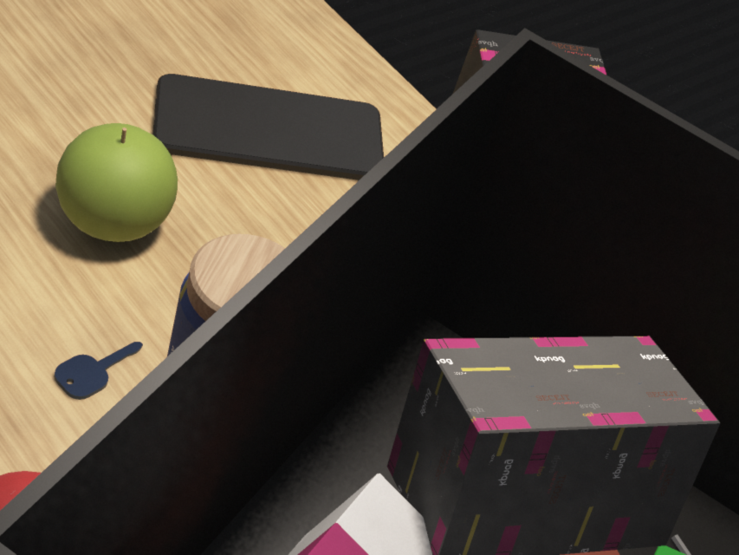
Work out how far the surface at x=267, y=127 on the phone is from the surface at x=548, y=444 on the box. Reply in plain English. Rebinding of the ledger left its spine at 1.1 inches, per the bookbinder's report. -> I get 16.5 inches.
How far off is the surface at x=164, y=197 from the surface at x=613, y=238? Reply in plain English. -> About 10.4 inches, straight-line.
